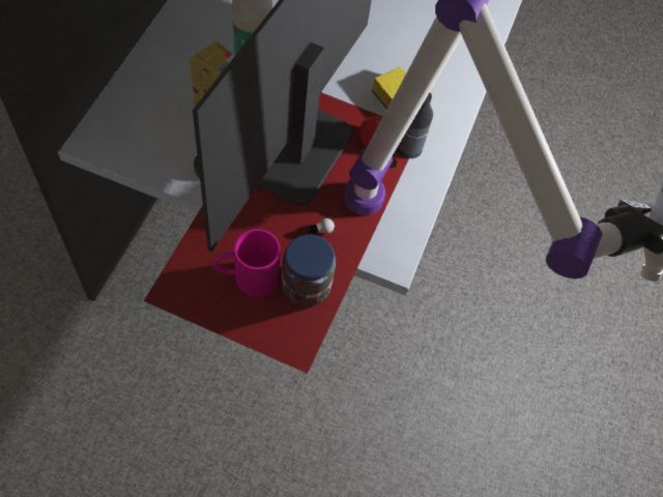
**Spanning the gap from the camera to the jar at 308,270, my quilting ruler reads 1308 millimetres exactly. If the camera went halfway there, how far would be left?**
654 millimetres

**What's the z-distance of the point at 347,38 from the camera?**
~1537 millimetres

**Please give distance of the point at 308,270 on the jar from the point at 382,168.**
~235 millimetres

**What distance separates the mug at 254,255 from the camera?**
~1417 millimetres

